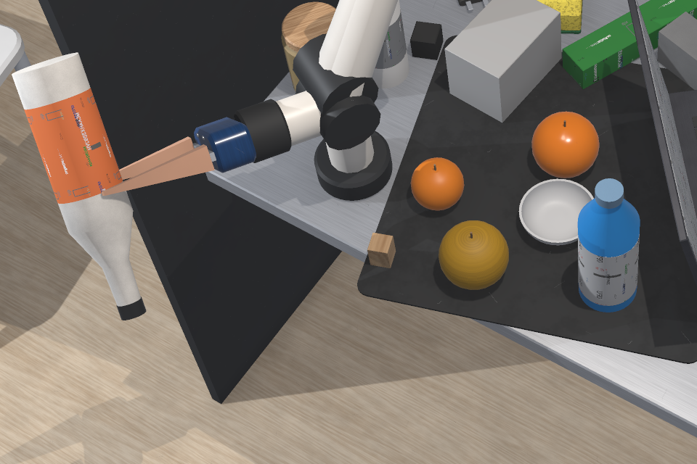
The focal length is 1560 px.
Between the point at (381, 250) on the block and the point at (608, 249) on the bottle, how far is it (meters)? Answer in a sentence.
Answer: The 3D distance between the point at (608, 249) on the bottle and the point at (381, 250) on the block comes to 0.29 m.
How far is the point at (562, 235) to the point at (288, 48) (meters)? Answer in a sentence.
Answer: Measured point to point, the point at (562, 235) and the point at (288, 48) are 0.41 m apart.
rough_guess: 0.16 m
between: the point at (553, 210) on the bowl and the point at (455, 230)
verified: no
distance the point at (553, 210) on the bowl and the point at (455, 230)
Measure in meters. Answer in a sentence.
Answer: The 3D distance between the point at (553, 210) on the bowl and the point at (455, 230) comes to 0.15 m.
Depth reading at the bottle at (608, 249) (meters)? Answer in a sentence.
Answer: Measured from the camera, the bottle at (608, 249) is 1.68 m away.
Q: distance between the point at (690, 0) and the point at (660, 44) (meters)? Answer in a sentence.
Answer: The segment joining the point at (690, 0) and the point at (660, 44) has a length of 0.08 m.
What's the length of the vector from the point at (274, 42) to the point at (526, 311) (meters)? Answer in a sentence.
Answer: Measured in 3D, the distance from the point at (274, 42) to the point at (526, 311) is 0.72 m.
